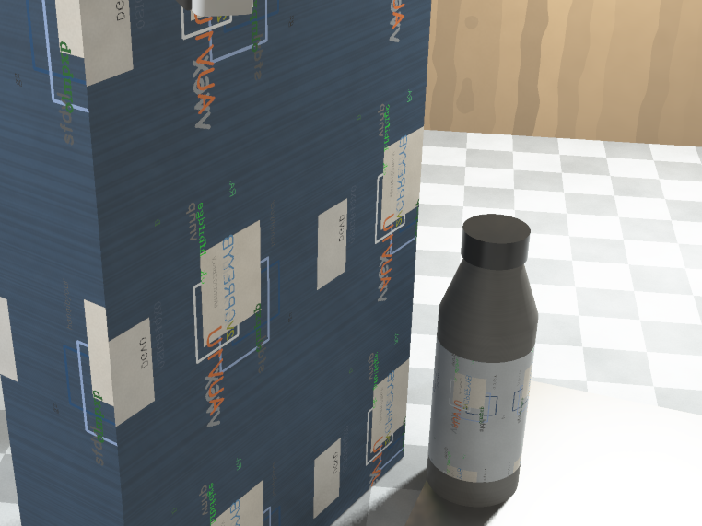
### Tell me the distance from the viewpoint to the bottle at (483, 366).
541 mm.

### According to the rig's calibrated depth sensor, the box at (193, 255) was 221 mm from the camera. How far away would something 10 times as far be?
2210 mm.

